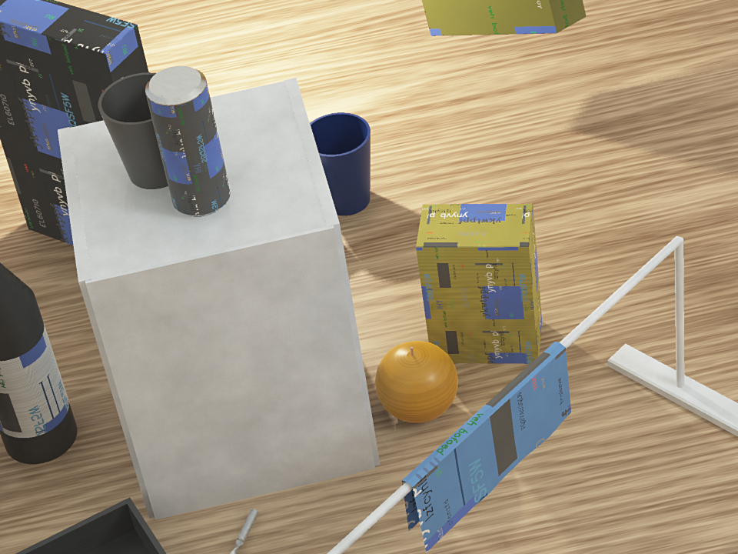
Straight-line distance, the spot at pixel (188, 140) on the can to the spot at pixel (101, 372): 0.5 meters.
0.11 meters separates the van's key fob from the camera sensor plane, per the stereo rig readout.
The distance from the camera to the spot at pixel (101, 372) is 2.1 meters.
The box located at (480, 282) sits 1.9 meters from the camera.
